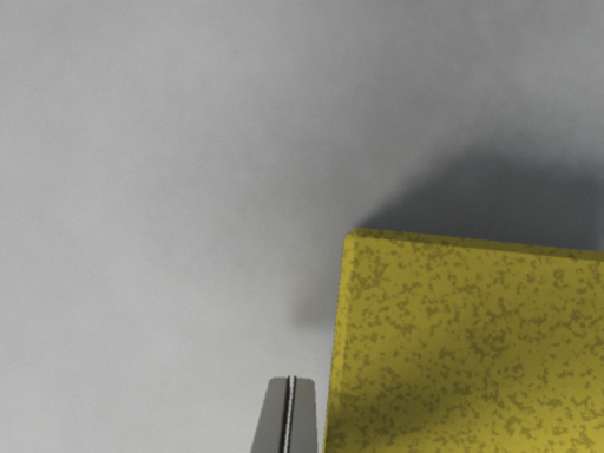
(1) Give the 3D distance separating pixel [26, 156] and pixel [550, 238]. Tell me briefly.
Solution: Looks like 16.2 cm.
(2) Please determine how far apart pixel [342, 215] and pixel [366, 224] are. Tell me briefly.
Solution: Close to 0.8 cm.
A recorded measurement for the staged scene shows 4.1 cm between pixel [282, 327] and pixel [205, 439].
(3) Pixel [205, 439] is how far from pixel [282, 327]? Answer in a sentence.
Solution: The stated value is 4.1 cm.
